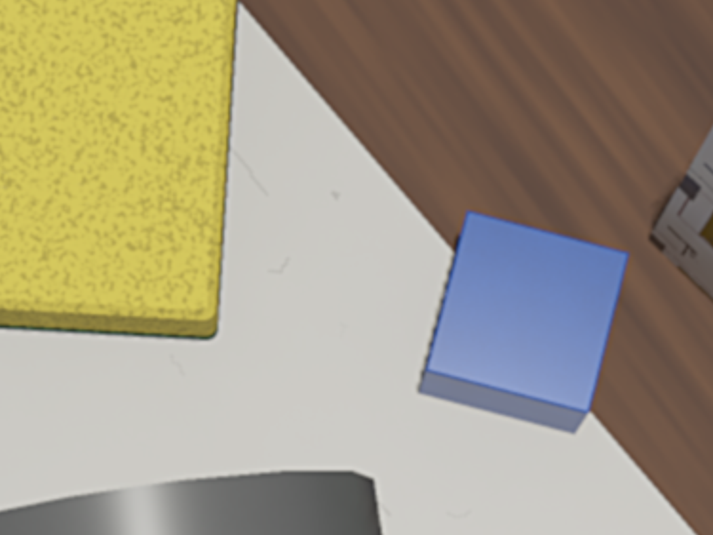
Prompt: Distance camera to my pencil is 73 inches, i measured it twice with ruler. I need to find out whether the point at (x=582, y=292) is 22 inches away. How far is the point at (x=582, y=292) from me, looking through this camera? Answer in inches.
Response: Somewhere near 30.6 inches.

